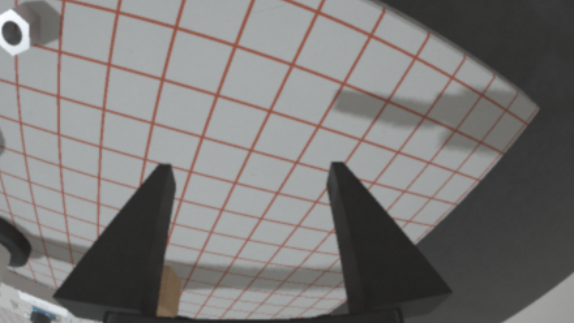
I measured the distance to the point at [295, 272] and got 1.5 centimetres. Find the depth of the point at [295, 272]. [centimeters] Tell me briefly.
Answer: 1.5 centimetres can't be right. It looks like about 34.5 centimetres.
